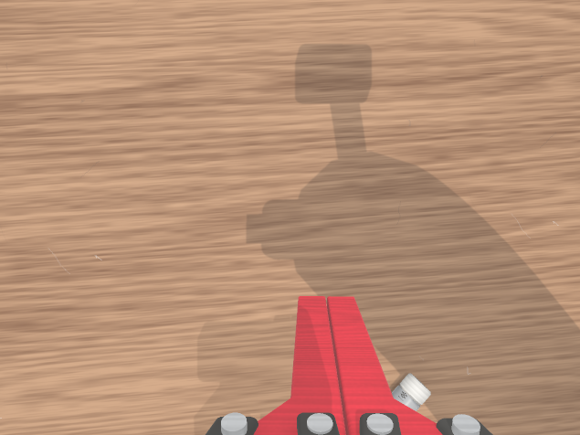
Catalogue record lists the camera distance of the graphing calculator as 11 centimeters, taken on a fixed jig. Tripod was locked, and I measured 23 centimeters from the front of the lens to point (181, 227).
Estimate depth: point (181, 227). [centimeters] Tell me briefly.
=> The stated value is 23 cm.
